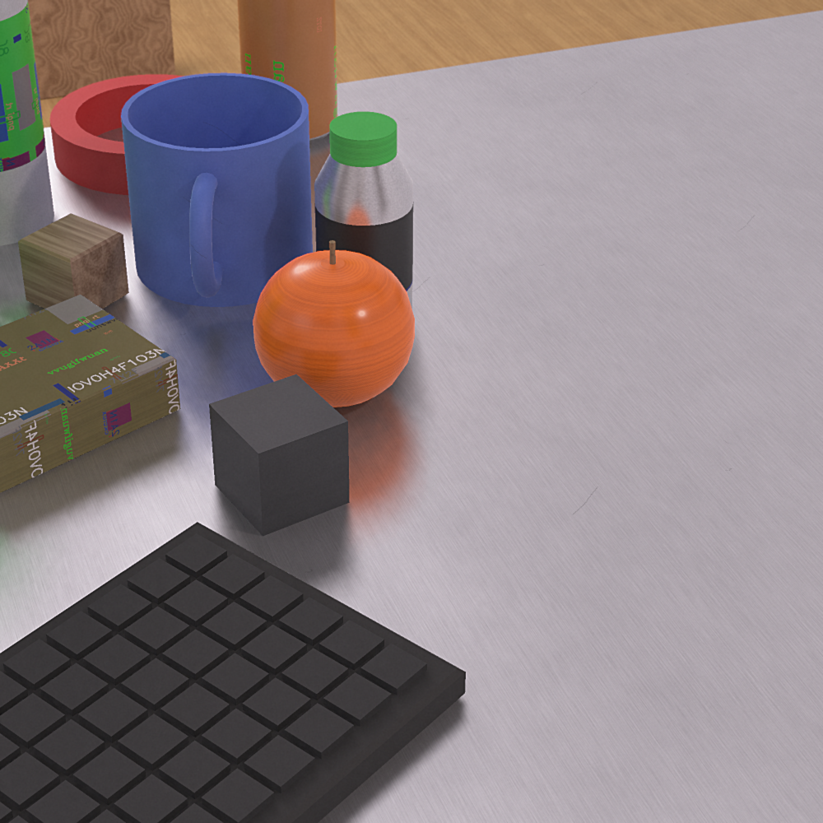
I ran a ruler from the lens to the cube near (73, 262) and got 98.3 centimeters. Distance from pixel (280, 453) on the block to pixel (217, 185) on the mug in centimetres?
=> 22.2 centimeters.
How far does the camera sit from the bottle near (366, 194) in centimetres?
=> 95.3 centimeters.
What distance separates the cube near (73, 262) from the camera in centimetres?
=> 98.3 centimeters.
